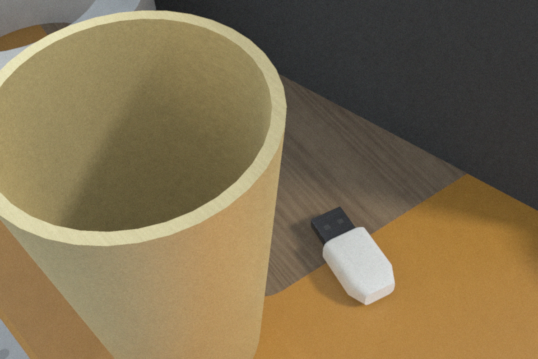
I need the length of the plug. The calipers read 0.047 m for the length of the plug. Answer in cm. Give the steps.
Real span ≈ 4.7 cm (as stated)
No estimate is needed, so the answer is 4.7 cm.
